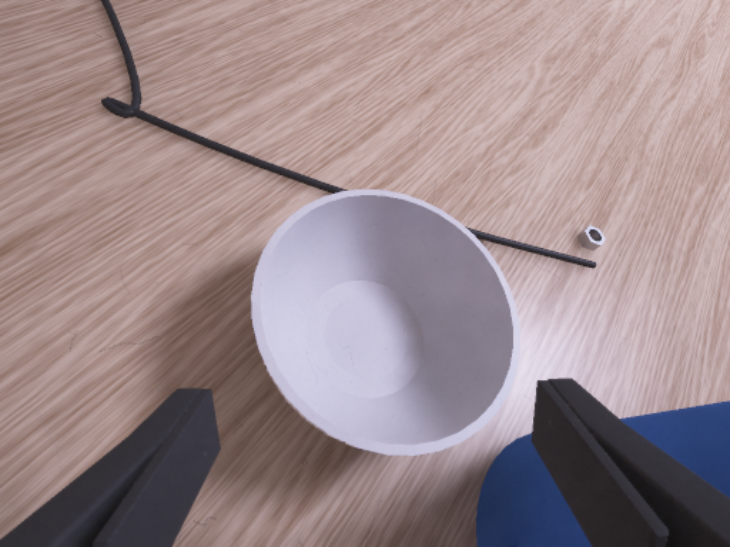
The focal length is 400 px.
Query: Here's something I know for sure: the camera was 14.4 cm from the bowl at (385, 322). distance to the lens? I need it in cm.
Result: 14.4 centimetres
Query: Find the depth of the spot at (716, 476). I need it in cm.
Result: About 6.8 centimetres
